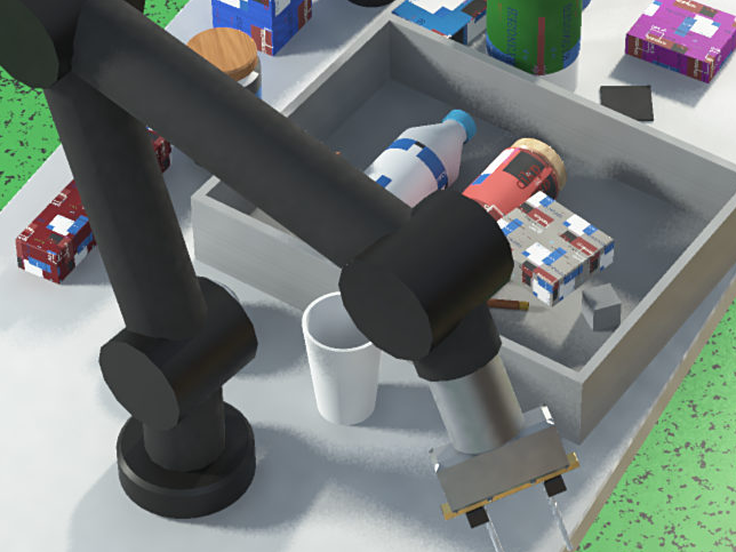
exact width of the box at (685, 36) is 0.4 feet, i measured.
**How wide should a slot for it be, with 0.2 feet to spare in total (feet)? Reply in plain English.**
That comes to 0.6 feet.

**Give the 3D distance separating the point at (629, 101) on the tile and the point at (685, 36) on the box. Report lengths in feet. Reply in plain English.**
Going straight from the point at (629, 101) on the tile to the point at (685, 36) on the box covers 0.4 feet.

